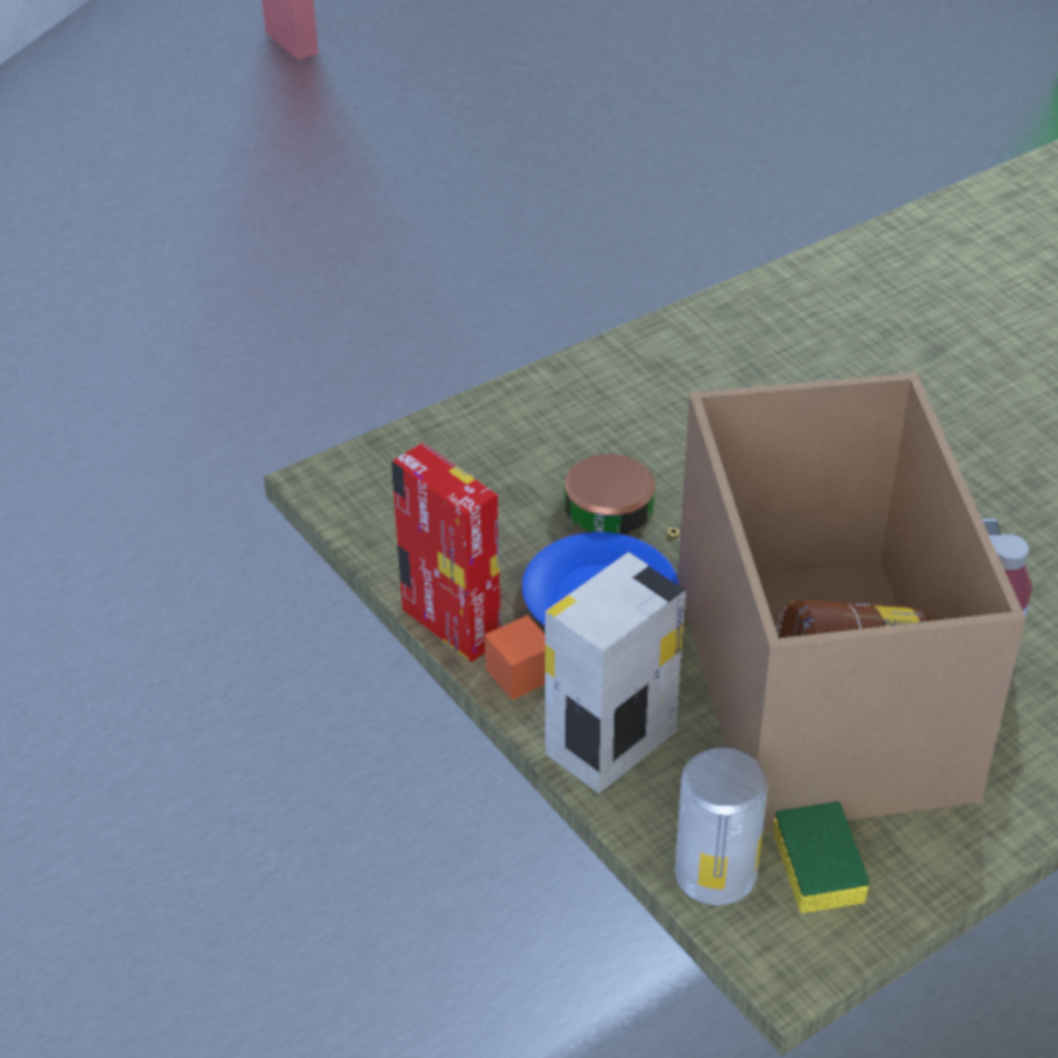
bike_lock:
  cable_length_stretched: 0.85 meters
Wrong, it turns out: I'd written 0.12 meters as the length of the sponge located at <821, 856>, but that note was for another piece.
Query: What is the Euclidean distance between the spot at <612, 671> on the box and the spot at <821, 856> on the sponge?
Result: 0.22 meters
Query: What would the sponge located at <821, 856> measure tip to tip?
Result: 0.09 meters
